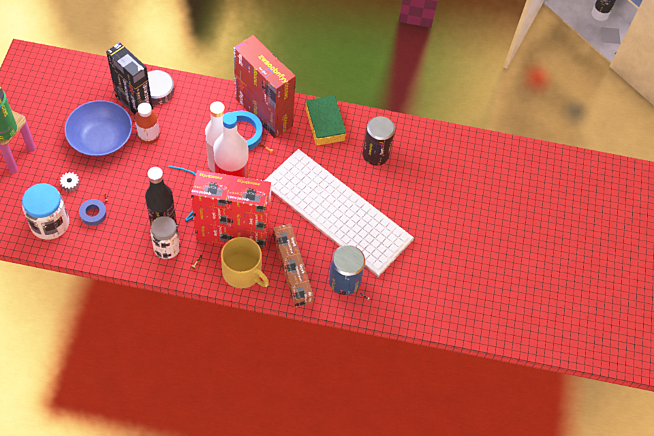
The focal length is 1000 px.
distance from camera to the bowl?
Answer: about 2.42 m
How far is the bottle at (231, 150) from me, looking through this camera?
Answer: about 2.17 m
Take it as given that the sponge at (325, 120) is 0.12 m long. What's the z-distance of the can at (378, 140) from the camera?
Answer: about 2.31 m
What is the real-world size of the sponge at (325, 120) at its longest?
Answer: 0.12 m
